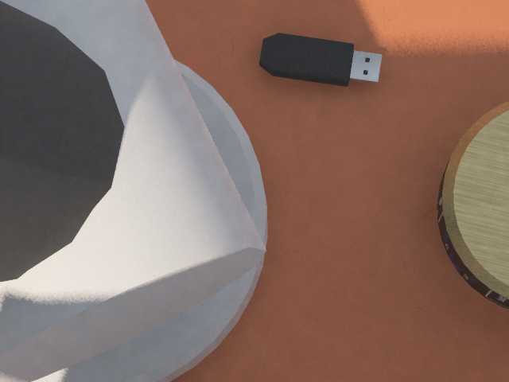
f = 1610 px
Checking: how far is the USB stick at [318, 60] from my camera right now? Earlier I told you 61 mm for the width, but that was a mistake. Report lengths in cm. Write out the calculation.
True size: about 1.8 cm
Edges: (317, 82), (323, 39)
Size in pixels = sqrt((323 - 317)^2 + (82 - 39)^2) = 43 px
Distance = focal length * true size / size in pixels = 1610 * 1.8 / 43 = 67.4 cm
